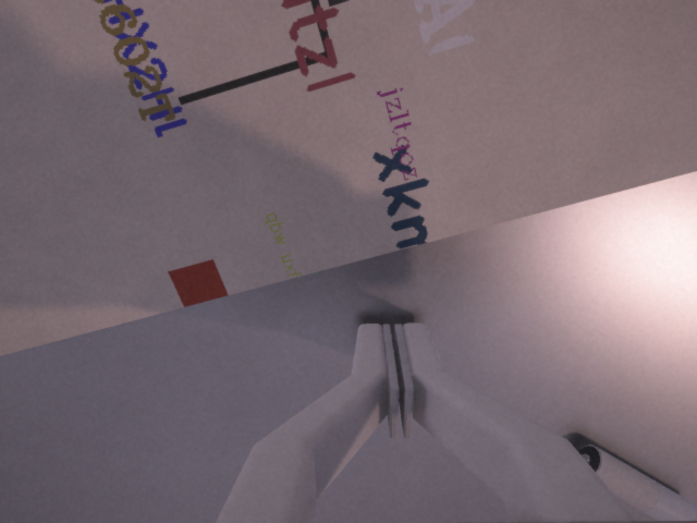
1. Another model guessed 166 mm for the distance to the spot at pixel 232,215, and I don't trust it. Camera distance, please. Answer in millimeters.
approx. 127 mm
